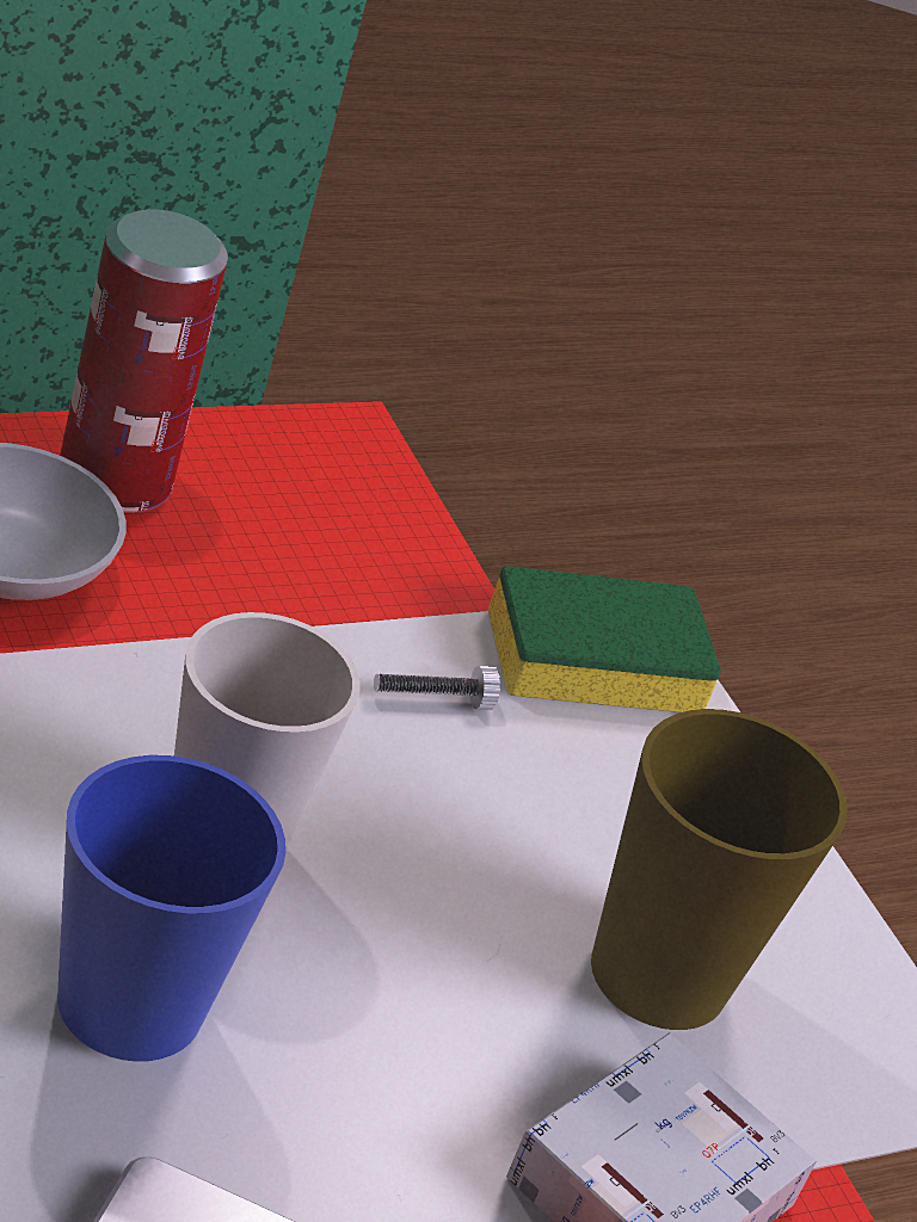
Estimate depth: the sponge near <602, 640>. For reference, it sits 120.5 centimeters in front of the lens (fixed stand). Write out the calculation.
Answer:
Distance from the camera ≈ 120.5 cm (as stated)
Answer: 120.5 cm
